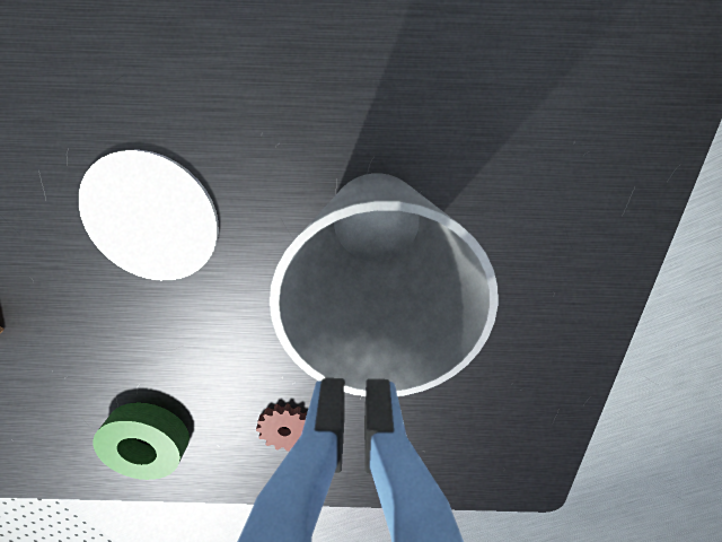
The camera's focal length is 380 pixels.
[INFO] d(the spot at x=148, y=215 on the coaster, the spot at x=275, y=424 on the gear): 188 millimeters.
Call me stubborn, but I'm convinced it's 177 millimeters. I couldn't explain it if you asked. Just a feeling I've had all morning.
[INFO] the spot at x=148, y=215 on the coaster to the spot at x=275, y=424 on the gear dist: 188 millimeters.
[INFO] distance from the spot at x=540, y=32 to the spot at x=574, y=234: 120 millimeters.
